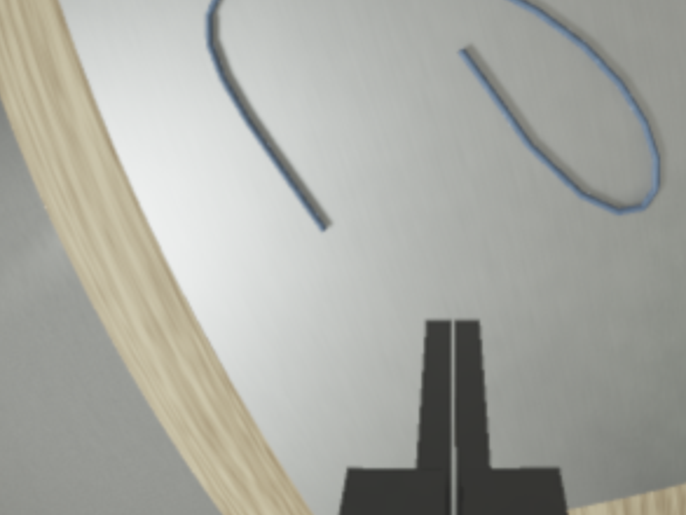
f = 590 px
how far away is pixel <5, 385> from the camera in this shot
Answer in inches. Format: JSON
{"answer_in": 69.4}
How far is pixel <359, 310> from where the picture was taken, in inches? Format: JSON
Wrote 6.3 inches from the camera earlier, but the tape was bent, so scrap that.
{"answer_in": 14.3}
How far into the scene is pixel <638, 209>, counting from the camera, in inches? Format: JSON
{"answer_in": 11.6}
